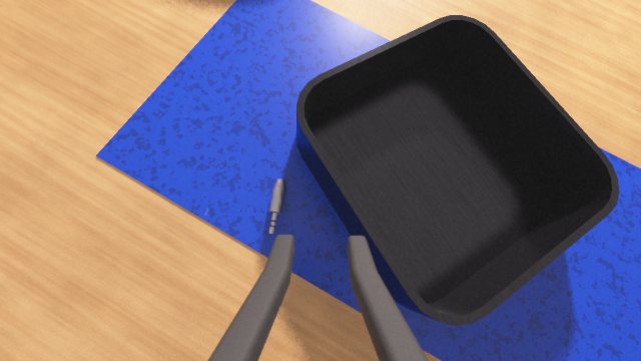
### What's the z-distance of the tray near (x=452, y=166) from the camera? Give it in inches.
8 in

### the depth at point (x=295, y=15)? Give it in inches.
9.3 in

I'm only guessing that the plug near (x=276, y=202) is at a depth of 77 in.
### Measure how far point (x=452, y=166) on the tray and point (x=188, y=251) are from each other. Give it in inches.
7.7 in

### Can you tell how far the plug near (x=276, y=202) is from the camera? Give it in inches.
7 in

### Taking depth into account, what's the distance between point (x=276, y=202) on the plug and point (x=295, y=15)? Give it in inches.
6.6 in

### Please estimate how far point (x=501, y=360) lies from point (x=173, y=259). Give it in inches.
8.6 in

